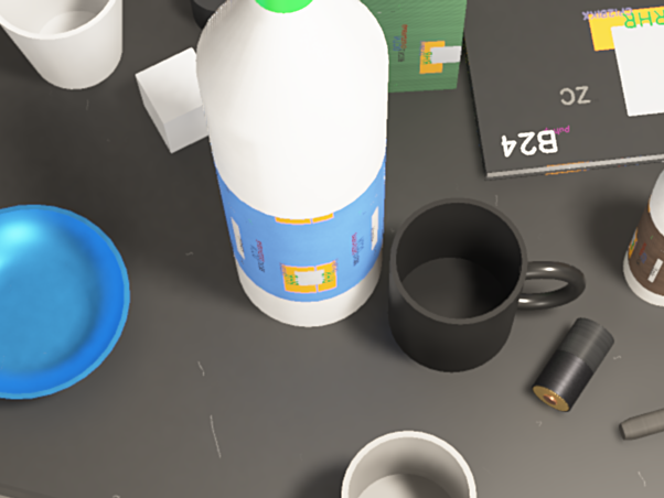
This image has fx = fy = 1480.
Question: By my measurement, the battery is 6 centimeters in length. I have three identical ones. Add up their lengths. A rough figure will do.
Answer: 18 centimeters

